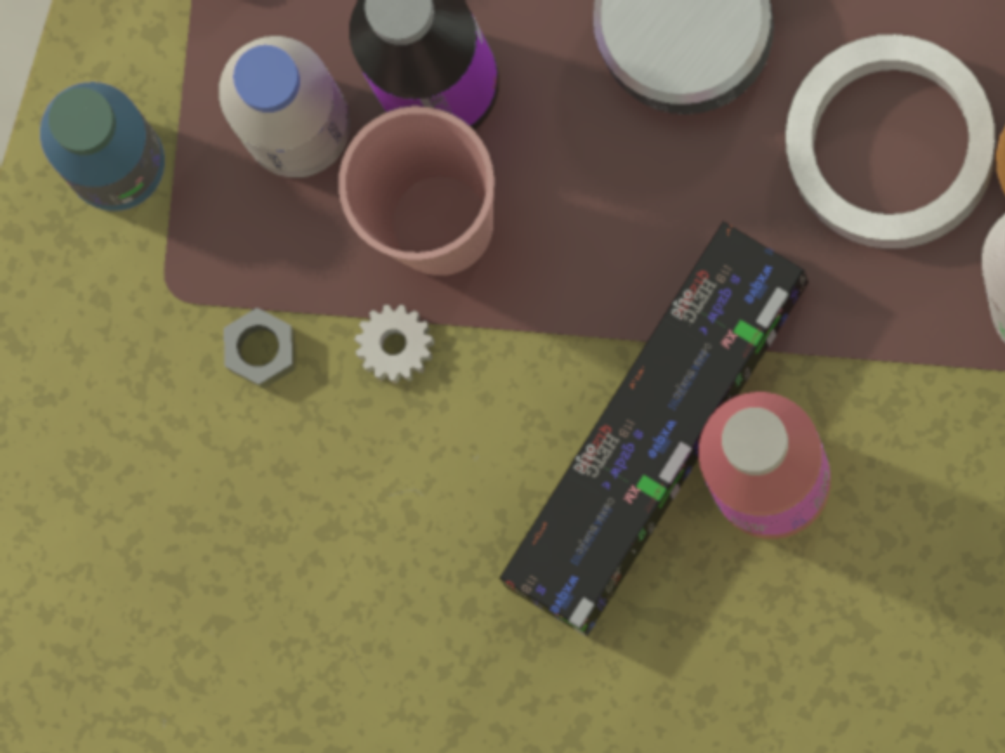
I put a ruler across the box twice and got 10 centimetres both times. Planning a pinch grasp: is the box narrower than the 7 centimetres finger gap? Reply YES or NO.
NO
